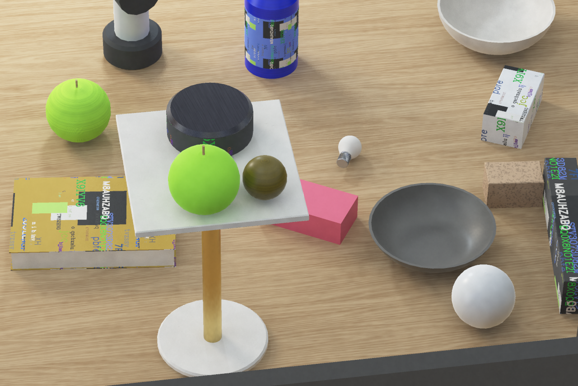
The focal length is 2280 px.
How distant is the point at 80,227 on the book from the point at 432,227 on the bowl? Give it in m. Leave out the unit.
0.39
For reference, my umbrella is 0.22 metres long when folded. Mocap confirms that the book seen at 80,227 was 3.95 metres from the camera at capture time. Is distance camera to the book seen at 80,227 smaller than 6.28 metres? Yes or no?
yes
